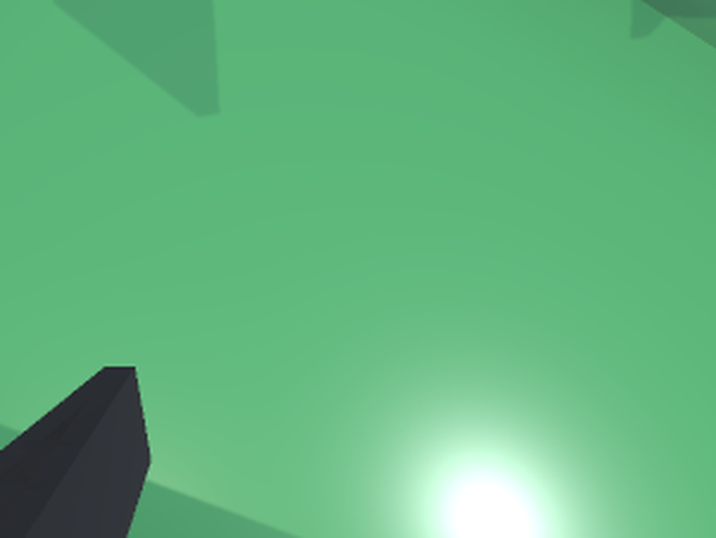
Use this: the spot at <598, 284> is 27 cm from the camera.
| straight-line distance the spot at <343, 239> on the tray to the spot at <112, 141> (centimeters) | 7 |
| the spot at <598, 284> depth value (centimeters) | 27 |
